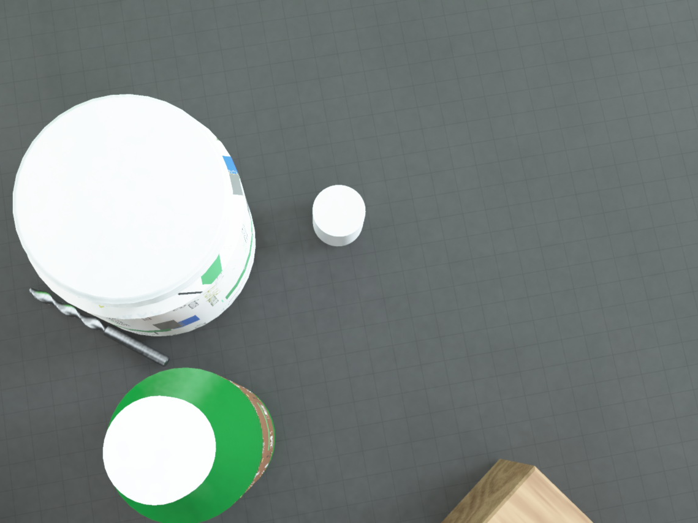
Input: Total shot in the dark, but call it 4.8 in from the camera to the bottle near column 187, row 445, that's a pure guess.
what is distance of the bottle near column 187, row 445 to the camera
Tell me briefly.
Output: Roughly 9.9 in.
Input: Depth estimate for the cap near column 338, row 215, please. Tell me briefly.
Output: It's roughly 16.1 in from the lens.
